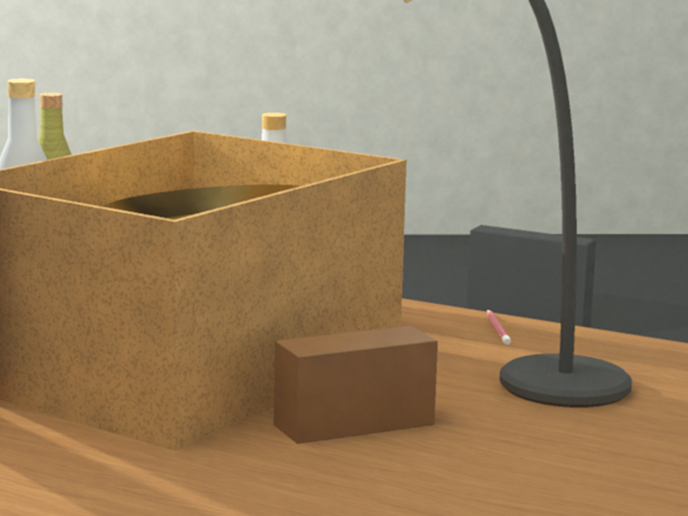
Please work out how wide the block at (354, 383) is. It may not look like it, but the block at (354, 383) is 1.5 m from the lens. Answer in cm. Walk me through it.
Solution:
Depth = 150.0 cm (as stated)
Edge pixels: (350, 332), (361, 434)
Apparent size = sqrt((361 - 350)^2 + (434 - 332)^2) = 103 px
Focal length: about 1600 px
True size = depth * apparent size / focal length = 150.0 * 103 / 1600 = 9.7 cm
